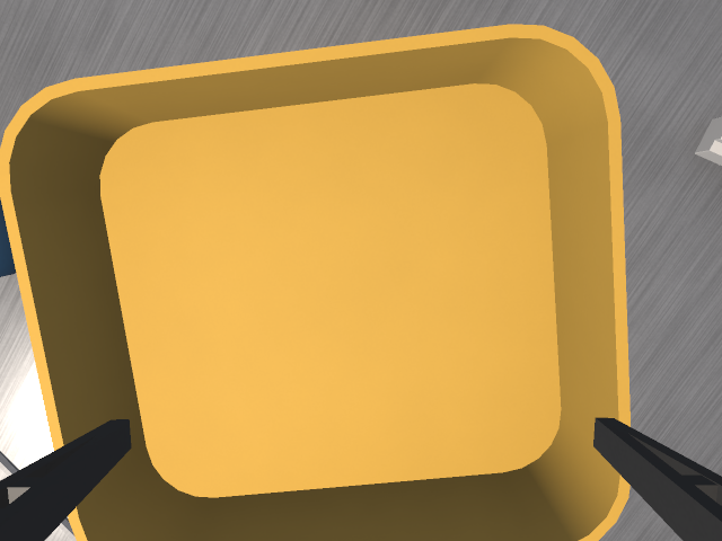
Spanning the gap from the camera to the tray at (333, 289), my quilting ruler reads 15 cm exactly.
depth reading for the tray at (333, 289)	15 cm
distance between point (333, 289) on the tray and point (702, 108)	13 cm
